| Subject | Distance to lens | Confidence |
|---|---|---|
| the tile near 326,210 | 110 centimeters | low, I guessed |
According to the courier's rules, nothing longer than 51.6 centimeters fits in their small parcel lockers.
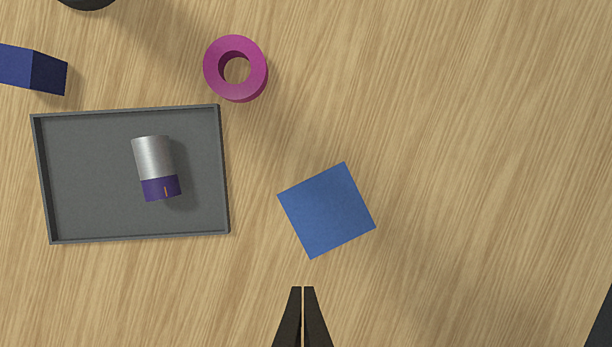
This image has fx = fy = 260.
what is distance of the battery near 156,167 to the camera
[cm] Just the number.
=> 24.6
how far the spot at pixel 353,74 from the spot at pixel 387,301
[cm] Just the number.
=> 25.5
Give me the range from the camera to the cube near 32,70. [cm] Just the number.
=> 23.6
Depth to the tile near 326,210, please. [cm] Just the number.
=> 28.4
